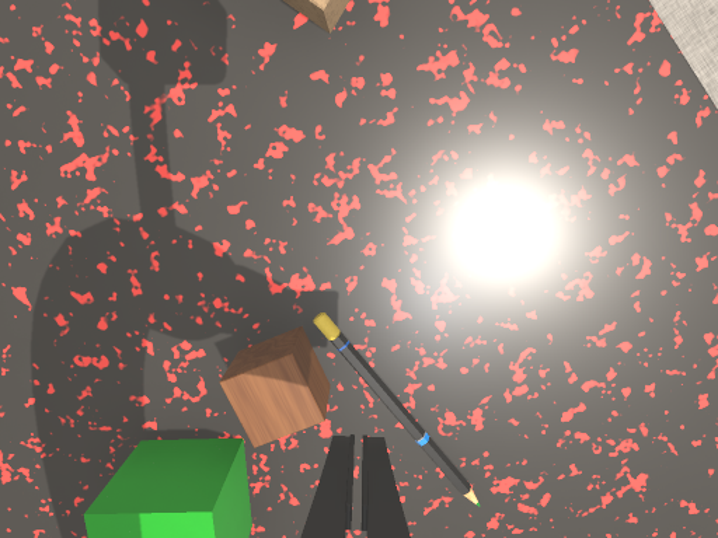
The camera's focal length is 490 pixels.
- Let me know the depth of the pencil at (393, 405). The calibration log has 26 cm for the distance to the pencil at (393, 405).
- 26 cm
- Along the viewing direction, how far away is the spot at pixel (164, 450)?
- 26 cm
